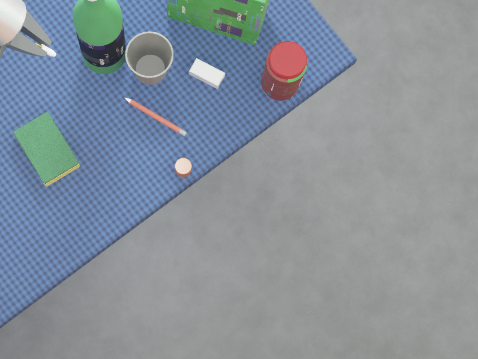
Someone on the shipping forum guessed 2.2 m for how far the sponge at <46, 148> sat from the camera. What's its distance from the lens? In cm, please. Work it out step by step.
True size ≈ 6.6 cm
Edges: (29, 159), (64, 138)
Size in pixels = √((64 - 29)² + (159 - 138)²) = 41 px
Focal length ≈ 1080 px
Depth = focal length × true size / size in pixels = 1080 × 6.6 / 41 = 173.9 cm
